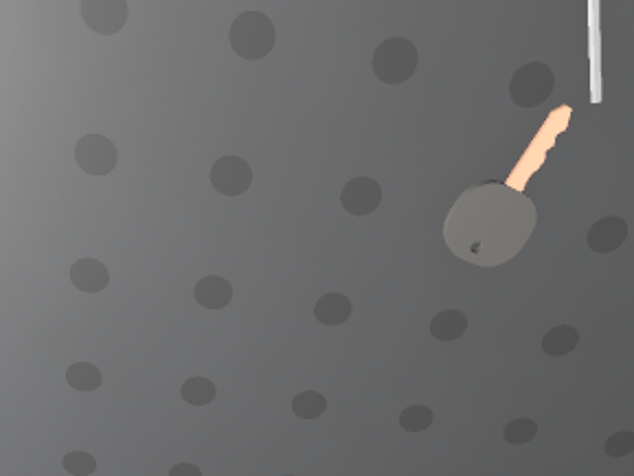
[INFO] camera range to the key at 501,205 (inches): 9.7
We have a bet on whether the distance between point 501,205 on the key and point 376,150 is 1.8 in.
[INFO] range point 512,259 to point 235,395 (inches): 4.2
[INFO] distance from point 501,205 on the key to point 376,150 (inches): 1.7
